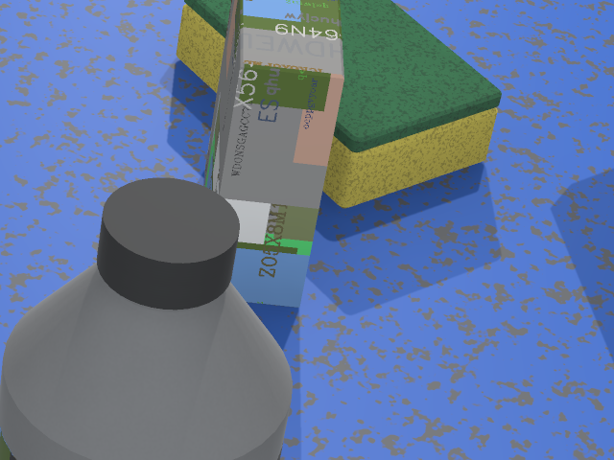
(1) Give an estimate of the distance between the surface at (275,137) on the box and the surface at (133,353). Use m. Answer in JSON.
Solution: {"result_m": 0.182}
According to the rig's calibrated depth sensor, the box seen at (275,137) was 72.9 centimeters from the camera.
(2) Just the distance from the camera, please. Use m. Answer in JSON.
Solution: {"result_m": 0.729}
